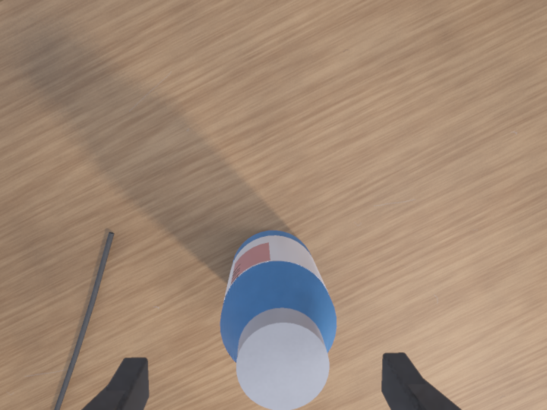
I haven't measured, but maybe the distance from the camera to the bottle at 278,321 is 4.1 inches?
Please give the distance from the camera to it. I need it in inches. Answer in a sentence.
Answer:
The bottle at 278,321 sits 5.7 inches from the camera.
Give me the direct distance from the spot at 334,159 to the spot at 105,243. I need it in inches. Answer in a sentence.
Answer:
A straight line from the spot at 334,159 to the spot at 105,243 would be 5.3 inches long.
